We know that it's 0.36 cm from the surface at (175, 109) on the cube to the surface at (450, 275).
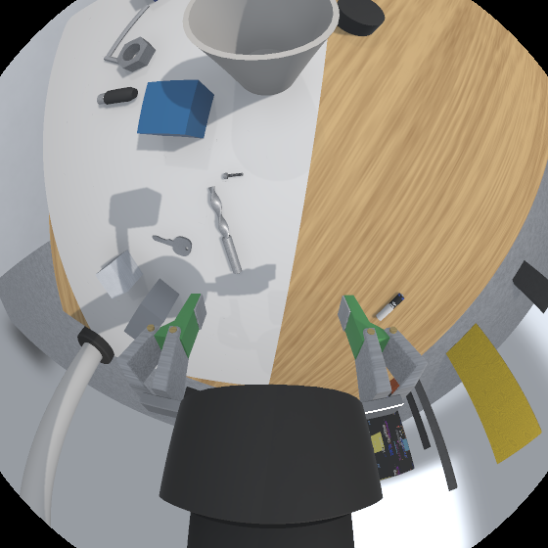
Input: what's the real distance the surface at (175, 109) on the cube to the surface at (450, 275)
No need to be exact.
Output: Roughly 0.36 m. The 0.36 cm figure must have the wrong number or unit.
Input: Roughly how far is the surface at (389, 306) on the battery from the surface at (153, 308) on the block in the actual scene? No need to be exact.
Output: About 0.28 m.
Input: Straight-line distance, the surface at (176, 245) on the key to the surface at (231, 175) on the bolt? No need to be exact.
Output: About 0.09 m.
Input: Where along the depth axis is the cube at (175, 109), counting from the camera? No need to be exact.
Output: I'd estimate 0.1 m.
